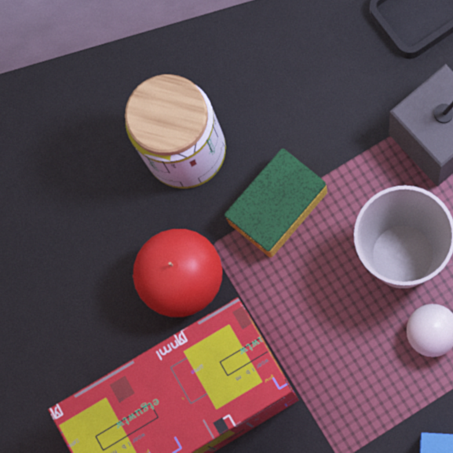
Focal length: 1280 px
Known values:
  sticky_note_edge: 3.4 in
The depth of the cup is 49.5 in.
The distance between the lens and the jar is 45.5 in.
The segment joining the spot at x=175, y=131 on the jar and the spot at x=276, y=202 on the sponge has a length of 5.2 in.
